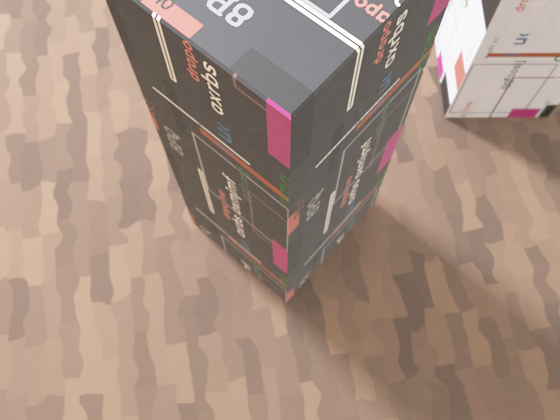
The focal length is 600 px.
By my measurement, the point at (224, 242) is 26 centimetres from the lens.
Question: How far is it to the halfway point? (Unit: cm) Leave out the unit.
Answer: 13

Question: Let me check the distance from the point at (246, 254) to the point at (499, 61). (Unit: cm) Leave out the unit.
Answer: 13.6

